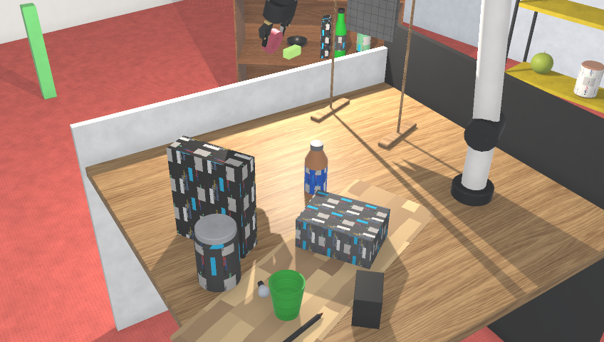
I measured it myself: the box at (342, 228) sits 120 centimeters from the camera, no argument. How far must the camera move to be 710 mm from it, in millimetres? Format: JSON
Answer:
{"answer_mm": 490}
